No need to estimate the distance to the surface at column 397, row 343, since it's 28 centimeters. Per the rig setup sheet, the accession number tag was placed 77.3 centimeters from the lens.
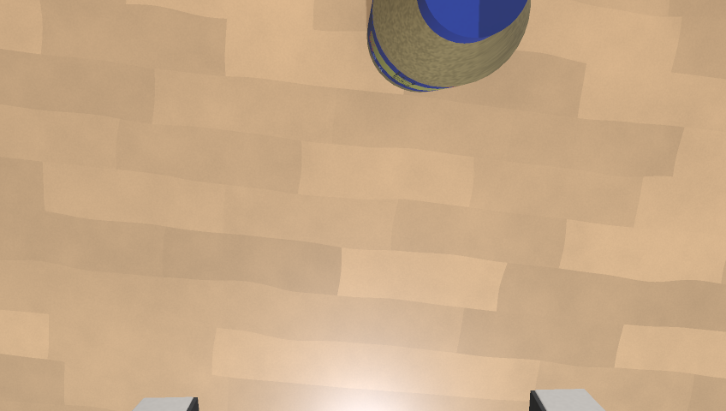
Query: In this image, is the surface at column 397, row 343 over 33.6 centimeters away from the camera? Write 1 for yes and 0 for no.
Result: 0
